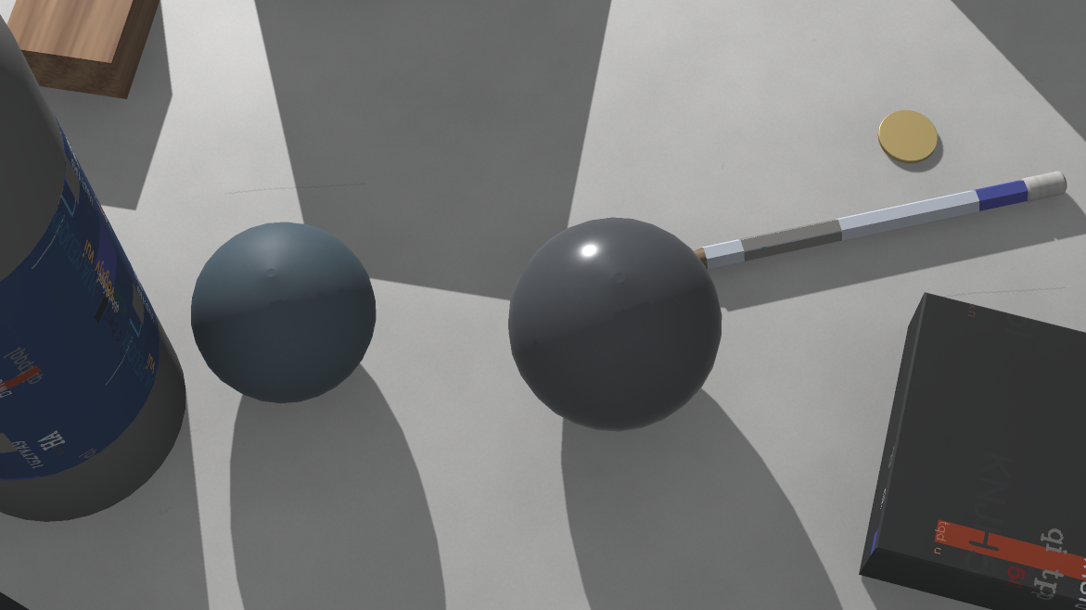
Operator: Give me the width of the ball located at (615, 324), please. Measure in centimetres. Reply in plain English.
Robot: The ball located at (615, 324) measures 6.4 cm across.
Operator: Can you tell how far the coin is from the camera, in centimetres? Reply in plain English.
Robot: The coin is at a depth of 59 cm.
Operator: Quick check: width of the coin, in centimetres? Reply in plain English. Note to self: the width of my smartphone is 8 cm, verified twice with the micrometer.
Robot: Edge to edge, the coin spans 2.1 cm.
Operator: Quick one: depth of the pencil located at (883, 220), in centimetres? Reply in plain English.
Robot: In camera coordinates, the pencil located at (883, 220) has a depth of 56.8 cm.
